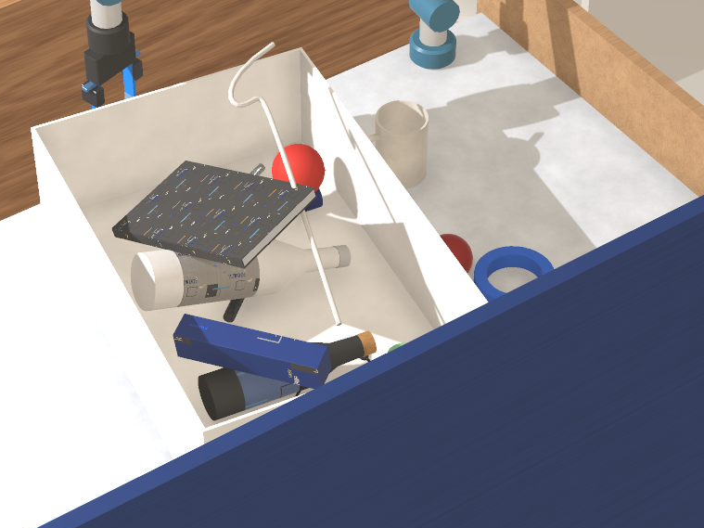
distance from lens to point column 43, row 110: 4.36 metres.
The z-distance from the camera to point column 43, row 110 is 4.36 metres.
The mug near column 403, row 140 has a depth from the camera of 4.21 metres.
